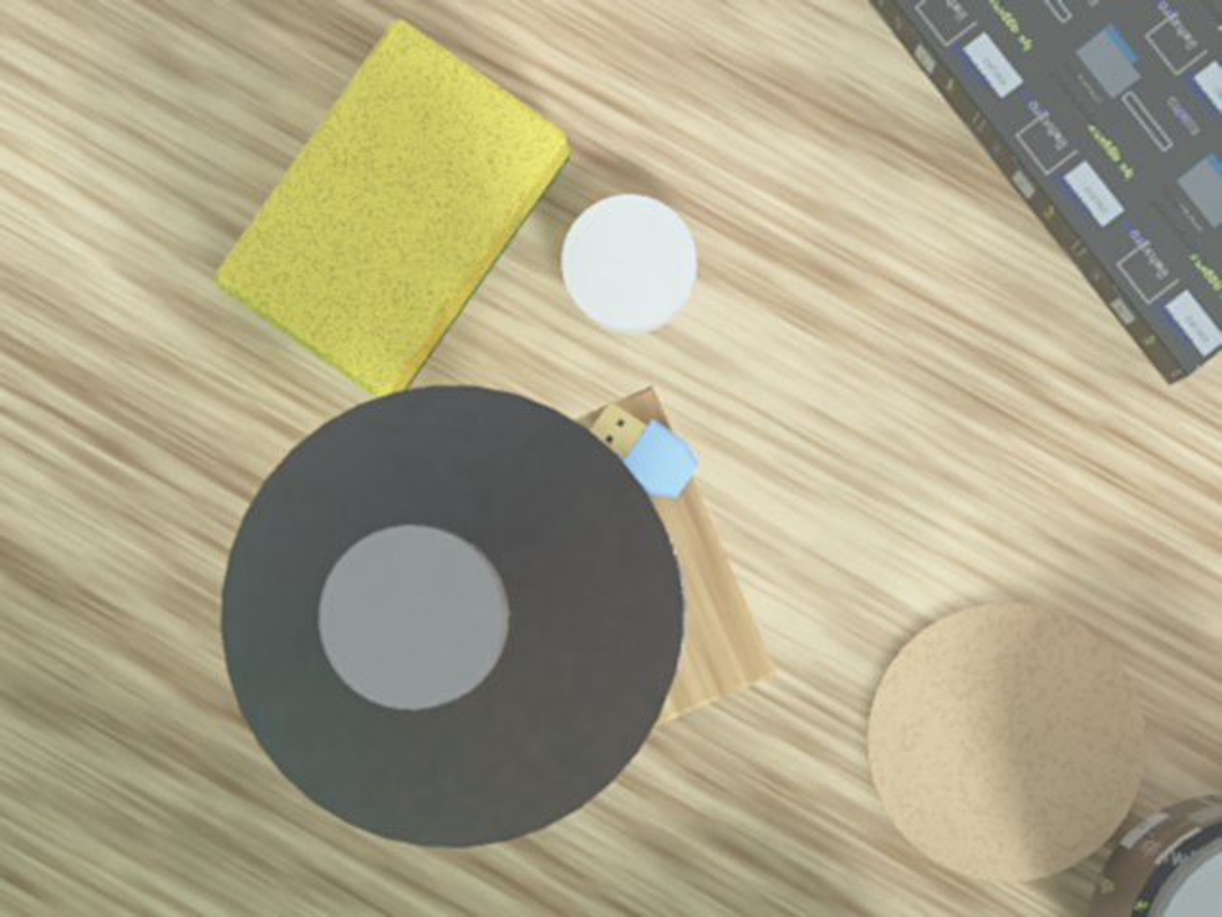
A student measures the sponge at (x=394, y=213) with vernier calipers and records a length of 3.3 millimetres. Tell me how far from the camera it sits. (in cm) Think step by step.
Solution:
3.3 millimetres can't be right, so I'll go by the picture.
Physical size ≈ 10.3 cm
Opposite edges: (301, 345), (487, 80)
Apparent size = √((487 − 301)² + (345 − 80)²) = 324 px
Focal length ≈ 2950 px
Distance = focal length × physical size ÷ apparent size = 2950 × 10.3 ÷ 324 = 93.8 cm
